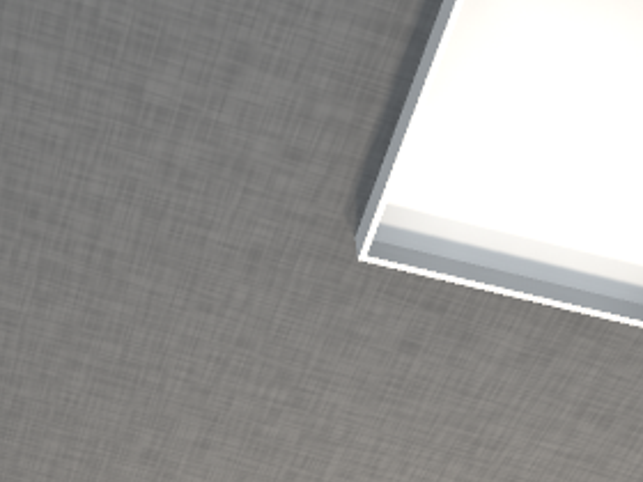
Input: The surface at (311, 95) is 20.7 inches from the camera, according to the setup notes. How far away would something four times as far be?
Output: 82.8 inches
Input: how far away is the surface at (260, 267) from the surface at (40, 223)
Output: 5 inches
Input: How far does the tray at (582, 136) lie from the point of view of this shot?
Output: 21.3 inches
